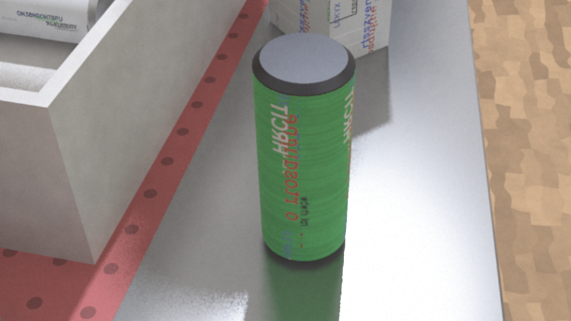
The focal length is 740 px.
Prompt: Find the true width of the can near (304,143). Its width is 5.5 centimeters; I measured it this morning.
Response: 5.5 centimeters.

